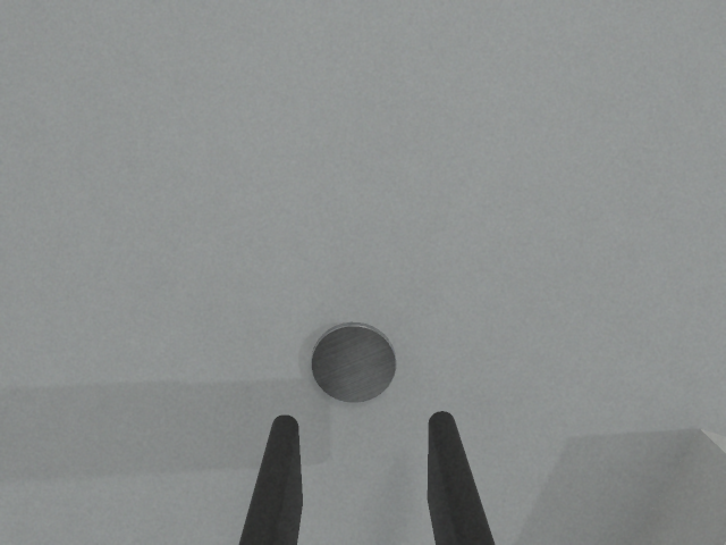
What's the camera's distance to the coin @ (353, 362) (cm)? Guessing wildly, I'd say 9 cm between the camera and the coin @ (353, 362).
about 11.4 cm
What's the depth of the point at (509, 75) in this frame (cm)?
about 9.9 cm
